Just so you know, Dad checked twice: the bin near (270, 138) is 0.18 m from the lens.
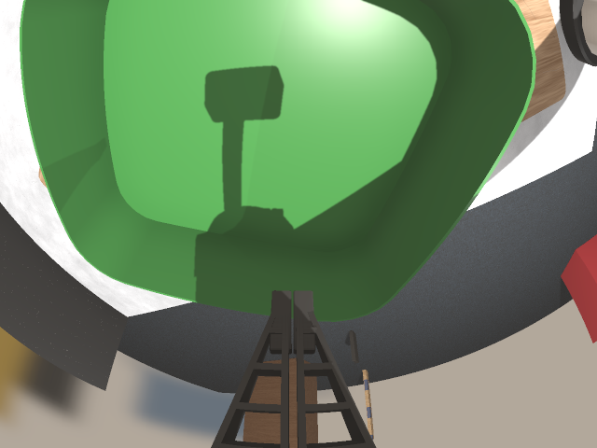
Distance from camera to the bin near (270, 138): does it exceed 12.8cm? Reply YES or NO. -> YES
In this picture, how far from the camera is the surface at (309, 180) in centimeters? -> approximately 20.6cm
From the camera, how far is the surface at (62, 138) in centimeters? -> approximately 10.9cm
